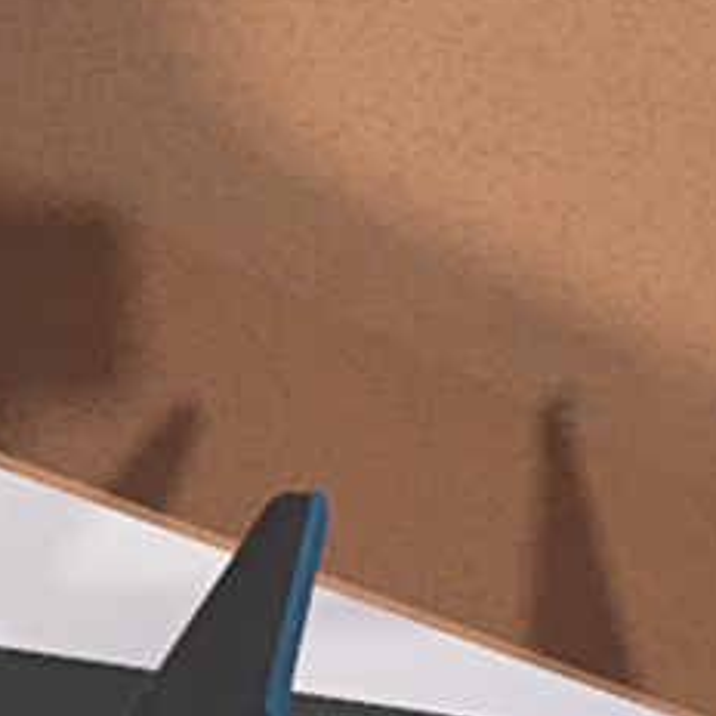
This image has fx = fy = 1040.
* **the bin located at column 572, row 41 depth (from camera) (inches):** 8.4
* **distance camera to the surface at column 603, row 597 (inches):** 10
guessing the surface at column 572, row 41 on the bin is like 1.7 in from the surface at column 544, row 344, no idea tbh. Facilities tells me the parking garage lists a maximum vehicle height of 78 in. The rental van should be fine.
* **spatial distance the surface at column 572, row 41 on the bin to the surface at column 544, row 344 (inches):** 3.4
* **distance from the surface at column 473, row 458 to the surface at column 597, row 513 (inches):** 1.5
